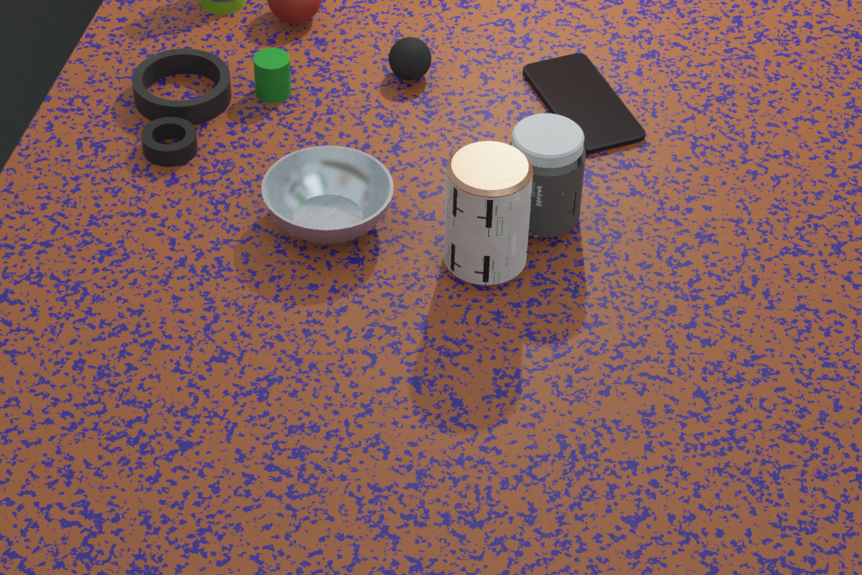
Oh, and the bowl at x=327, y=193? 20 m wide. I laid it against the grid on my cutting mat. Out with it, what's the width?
That 20 m doesn't fit this picture. I'd estimate 0.12 m.
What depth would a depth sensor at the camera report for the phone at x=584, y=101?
1.8 m
